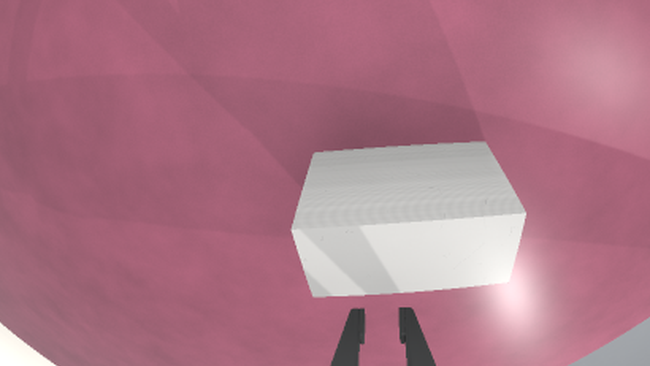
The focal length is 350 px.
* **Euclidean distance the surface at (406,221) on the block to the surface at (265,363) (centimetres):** 22.7
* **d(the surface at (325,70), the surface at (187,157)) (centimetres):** 7.8
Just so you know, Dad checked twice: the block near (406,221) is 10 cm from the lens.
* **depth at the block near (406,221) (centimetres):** 10
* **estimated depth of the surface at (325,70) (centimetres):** 12.7
